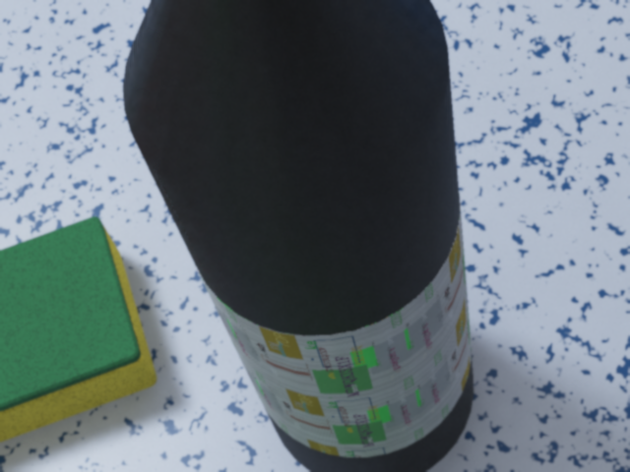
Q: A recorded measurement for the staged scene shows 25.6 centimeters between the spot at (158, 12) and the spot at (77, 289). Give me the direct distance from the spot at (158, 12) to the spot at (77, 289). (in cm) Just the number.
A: 25.6
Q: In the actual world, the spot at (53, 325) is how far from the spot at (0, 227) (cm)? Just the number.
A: 9
